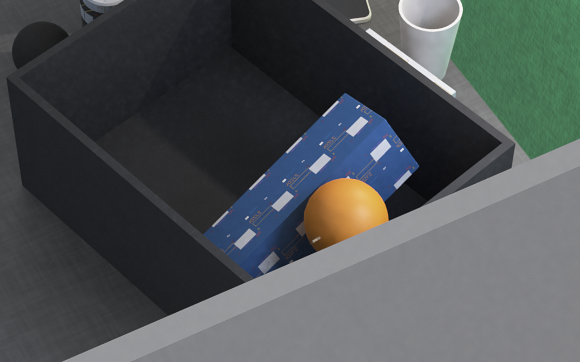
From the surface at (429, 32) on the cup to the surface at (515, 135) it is 0.7 m.
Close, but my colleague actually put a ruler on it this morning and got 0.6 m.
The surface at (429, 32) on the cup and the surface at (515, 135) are 0.6 m apart.
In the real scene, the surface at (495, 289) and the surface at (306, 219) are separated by 0.4 m, point to point.
